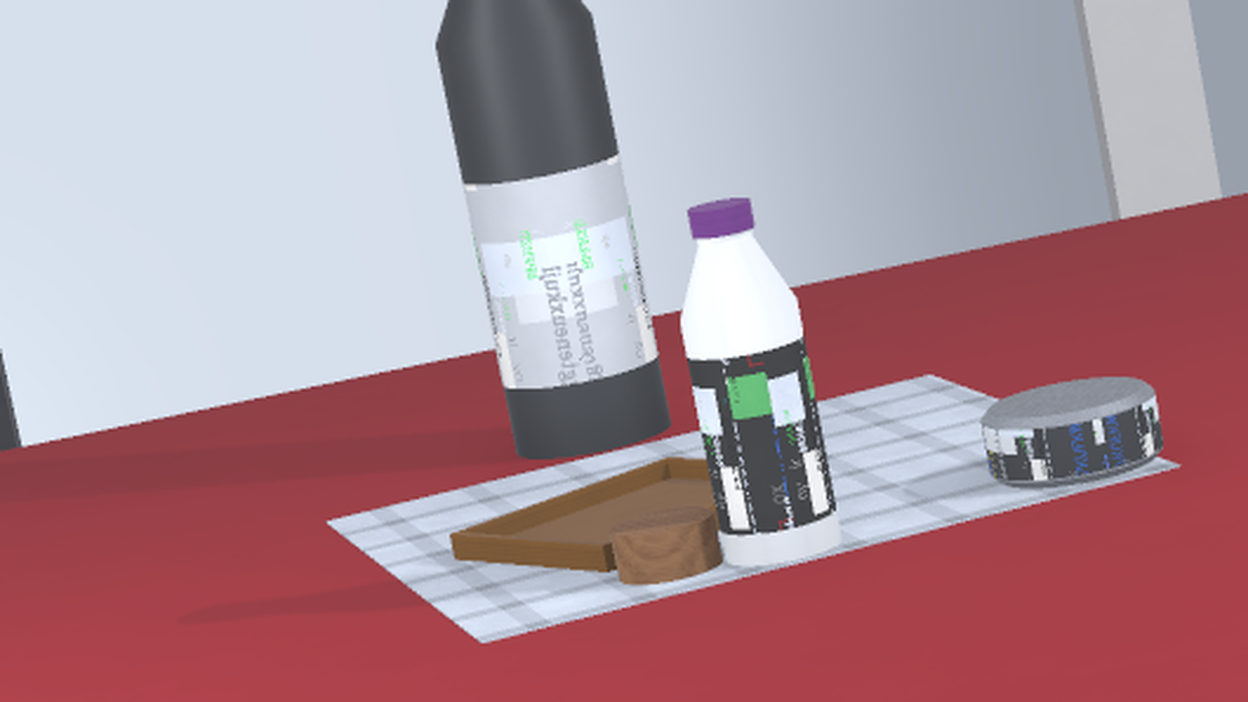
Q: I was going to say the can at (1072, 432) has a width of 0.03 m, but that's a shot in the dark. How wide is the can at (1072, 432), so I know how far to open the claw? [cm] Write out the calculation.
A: Depth: about 207.7 cm
Opposite edges: (987, 446), (1157, 418)
Apparent span = sqrt((1157 - 987)^2 + (446 - 418)^2) = 172 px
Focal length: about 4340 px
Real span = depth * apparent span / focal length = 207.7 * 172 / 4340 = 8.2 cm
